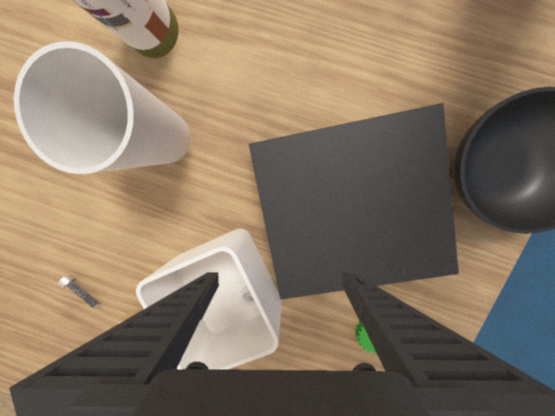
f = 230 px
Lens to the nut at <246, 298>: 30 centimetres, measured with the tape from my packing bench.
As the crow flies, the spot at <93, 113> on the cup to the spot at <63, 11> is 17.1 centimetres.
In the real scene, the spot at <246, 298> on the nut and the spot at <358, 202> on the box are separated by 18.7 centimetres, point to point.
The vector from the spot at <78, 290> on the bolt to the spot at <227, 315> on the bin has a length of 20.8 centimetres.
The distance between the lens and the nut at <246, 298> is 30 centimetres.
